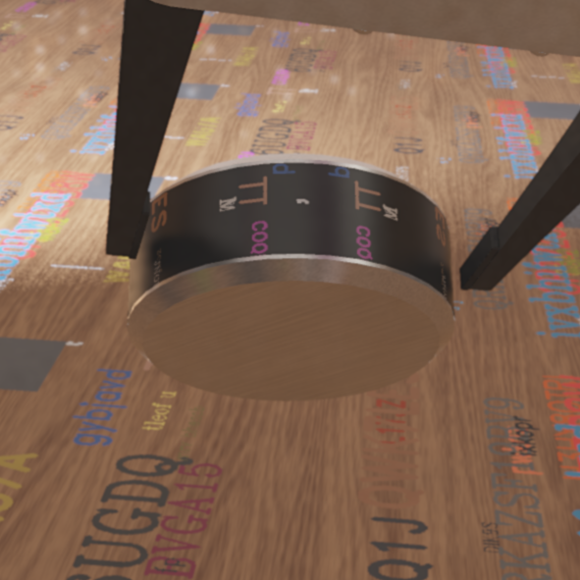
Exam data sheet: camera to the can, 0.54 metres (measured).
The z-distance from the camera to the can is 0.54 metres.
